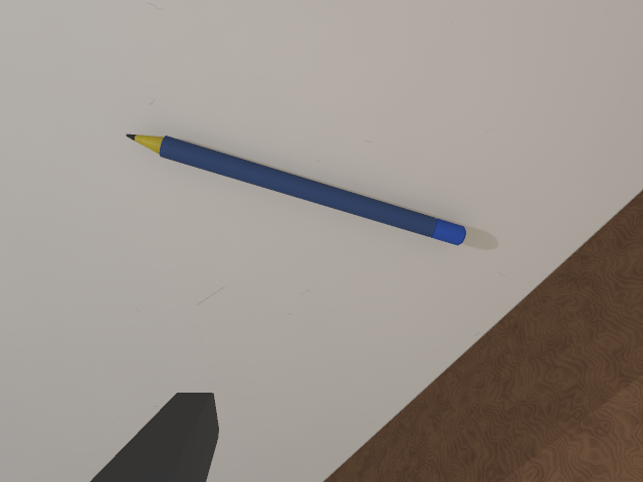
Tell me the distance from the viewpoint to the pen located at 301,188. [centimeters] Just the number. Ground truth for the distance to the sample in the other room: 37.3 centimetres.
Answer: 17.5
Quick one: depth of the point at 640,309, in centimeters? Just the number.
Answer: 33.7
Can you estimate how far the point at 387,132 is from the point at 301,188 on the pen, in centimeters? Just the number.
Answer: 3.9
